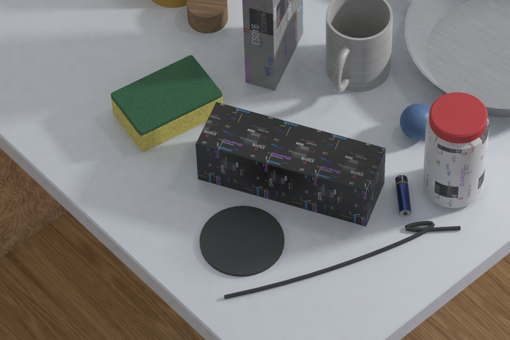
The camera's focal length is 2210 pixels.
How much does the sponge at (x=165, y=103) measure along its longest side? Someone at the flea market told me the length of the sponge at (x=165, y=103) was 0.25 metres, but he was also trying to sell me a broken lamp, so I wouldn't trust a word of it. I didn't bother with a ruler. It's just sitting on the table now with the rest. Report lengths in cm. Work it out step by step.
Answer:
Distance from the camera ≈ 260.4 cm
Opposite edges: (122, 125), (212, 80)
Apparent span = √((212 − 122)² + (125 − 80)²) = 101 px
Actual span = distance from the camera × apparent span / focal length = 260.4 × 101 / 2210 = 11.9 cm
